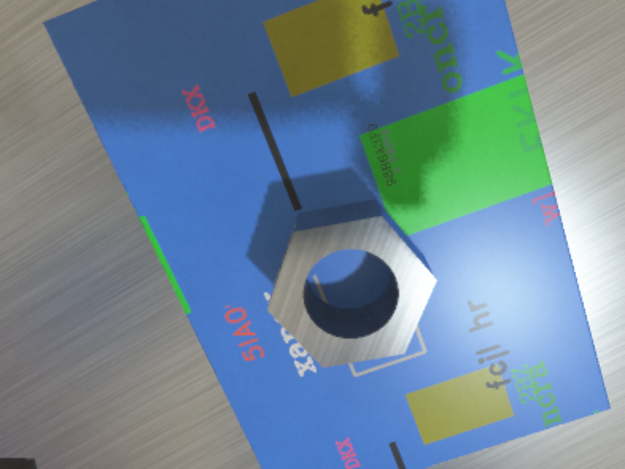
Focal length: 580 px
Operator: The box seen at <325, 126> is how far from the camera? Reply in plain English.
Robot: The depth is 15.8 cm.
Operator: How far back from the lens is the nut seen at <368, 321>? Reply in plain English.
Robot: Depth: 16 cm.
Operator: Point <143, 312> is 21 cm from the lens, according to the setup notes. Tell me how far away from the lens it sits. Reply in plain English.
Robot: Using the given value, 21 cm.
